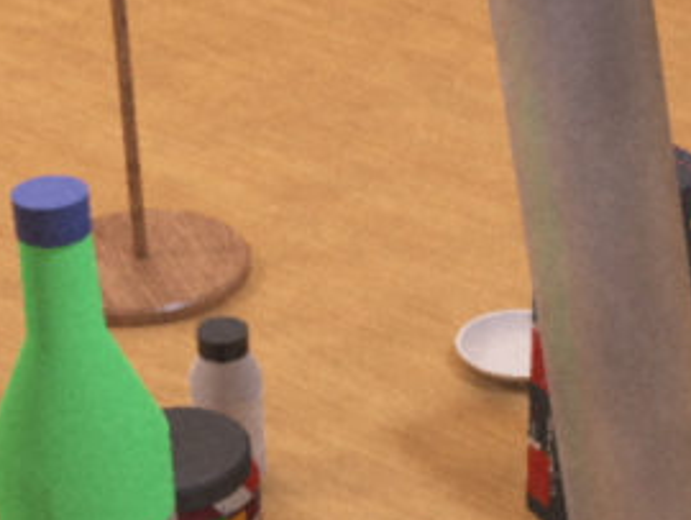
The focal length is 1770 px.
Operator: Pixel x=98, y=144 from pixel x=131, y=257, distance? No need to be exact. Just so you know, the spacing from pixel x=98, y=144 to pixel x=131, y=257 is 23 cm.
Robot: 23 cm.
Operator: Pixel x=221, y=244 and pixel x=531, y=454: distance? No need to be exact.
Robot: 37 cm.
